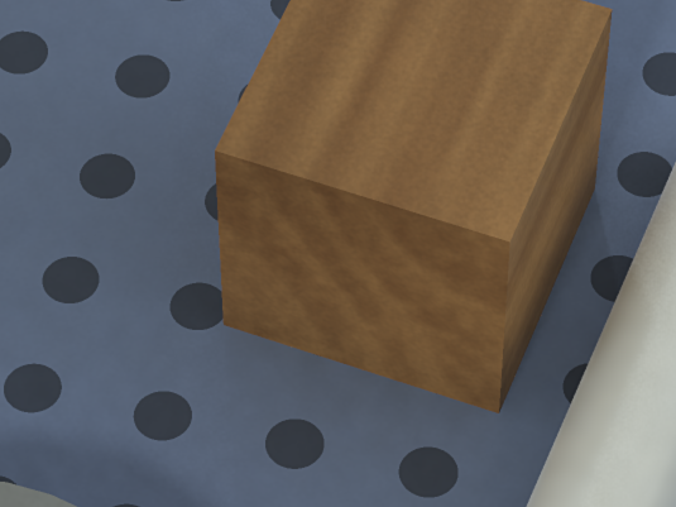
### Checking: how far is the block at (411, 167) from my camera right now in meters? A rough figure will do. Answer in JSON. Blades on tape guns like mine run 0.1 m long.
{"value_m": 0.43}

